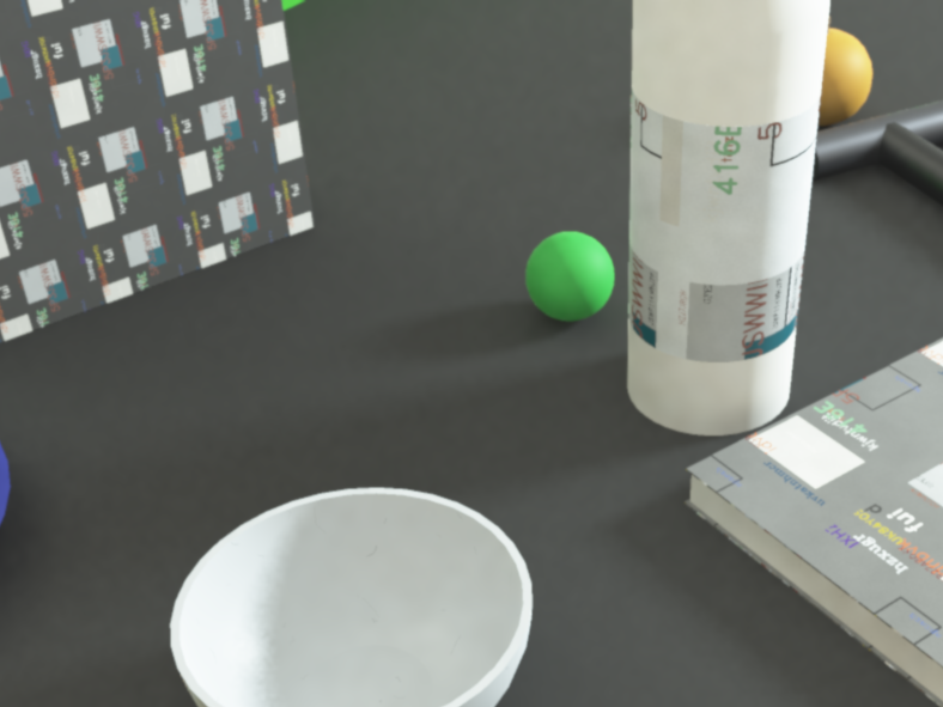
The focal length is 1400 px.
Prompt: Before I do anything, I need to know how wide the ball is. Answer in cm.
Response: 4.3

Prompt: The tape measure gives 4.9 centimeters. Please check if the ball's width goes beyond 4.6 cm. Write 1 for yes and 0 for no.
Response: 1

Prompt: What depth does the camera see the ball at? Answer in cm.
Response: 77.6

